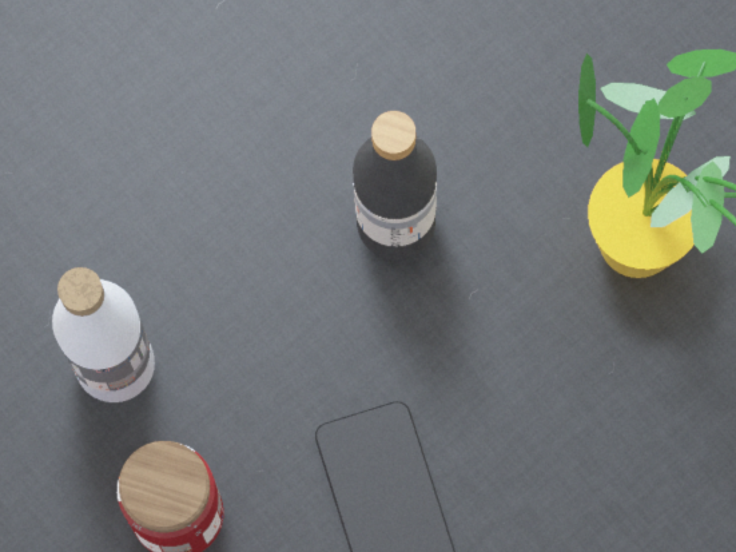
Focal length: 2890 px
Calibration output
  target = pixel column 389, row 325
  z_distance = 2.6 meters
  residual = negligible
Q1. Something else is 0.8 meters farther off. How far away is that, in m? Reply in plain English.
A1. That comes to 3.4 meters.

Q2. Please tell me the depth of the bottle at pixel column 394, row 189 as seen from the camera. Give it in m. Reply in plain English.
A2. The camera is separated from the bottle at pixel column 394, row 189 by 2.4 meters.

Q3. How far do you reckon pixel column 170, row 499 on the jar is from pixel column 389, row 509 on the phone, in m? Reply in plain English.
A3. Measured point to point, pixel column 170, row 499 on the jar and pixel column 389, row 509 on the phone are 0.2 meters apart.

